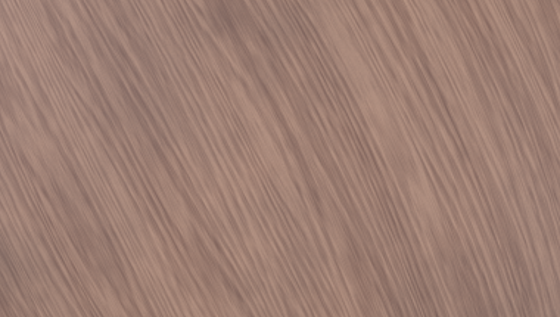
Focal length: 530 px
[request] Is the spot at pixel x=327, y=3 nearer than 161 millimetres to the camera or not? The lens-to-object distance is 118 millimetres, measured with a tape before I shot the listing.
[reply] yep
